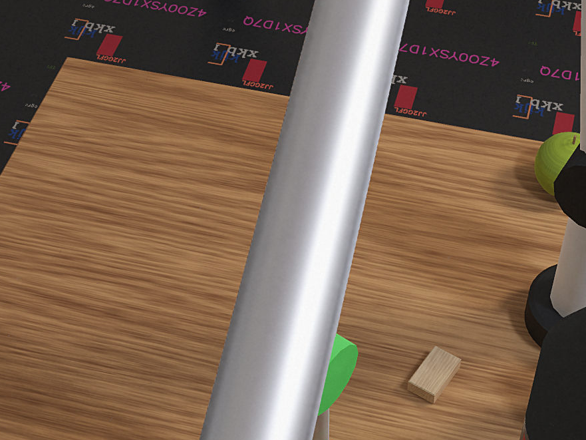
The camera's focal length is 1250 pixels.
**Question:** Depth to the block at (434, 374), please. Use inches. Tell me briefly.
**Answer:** Its depth is about 41.8 in.

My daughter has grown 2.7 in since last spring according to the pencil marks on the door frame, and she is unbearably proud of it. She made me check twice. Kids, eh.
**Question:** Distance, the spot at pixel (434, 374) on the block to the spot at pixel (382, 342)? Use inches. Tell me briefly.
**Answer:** Around 2.4 in.

